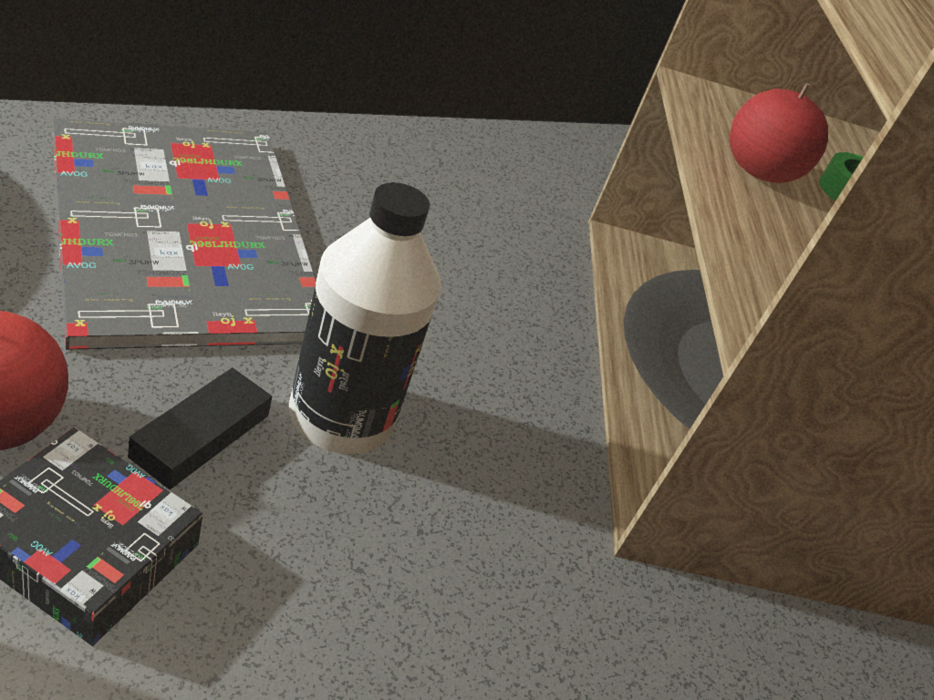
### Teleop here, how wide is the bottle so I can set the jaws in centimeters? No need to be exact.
7cm

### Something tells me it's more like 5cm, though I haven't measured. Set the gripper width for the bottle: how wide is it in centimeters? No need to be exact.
7cm

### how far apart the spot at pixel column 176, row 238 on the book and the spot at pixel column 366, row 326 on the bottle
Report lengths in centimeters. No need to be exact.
22cm

